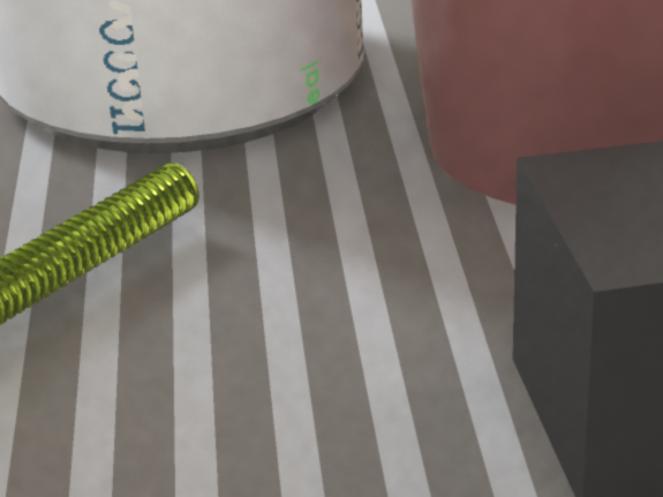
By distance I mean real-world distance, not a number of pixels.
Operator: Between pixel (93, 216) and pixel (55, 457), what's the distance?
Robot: roughly 1.6 inches
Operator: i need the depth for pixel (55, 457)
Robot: roughly 7.2 inches
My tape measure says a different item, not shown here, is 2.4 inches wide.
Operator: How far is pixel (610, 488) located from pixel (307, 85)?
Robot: roughly 4.1 inches
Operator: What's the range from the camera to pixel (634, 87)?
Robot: roughly 8.3 inches
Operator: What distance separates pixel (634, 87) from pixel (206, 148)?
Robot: roughly 2.9 inches
